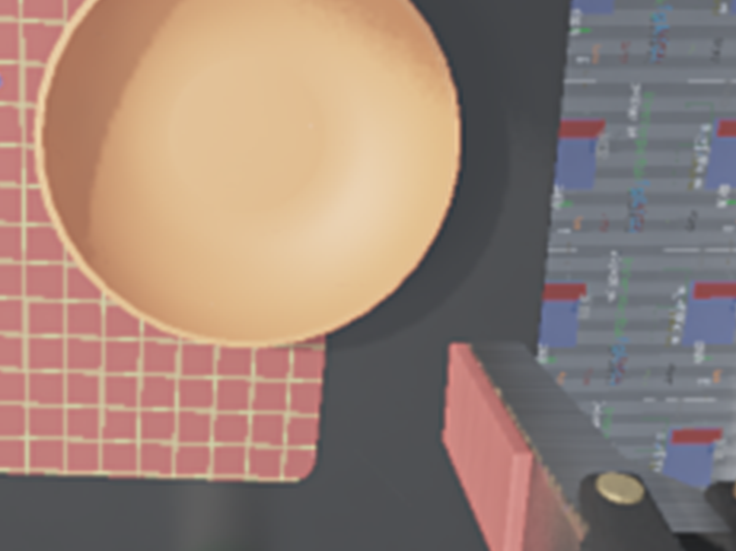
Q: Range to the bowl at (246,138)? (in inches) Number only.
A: 14.8
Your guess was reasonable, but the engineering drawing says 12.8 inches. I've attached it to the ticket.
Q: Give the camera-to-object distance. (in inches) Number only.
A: 12.8
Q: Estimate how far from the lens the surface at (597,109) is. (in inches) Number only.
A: 36.6
